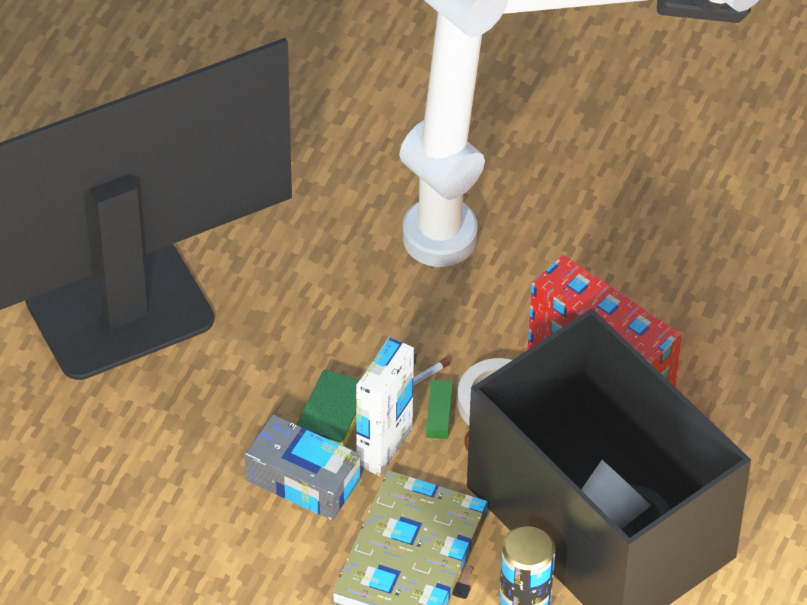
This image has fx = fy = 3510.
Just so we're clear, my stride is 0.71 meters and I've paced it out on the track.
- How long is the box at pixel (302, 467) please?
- 0.14 meters
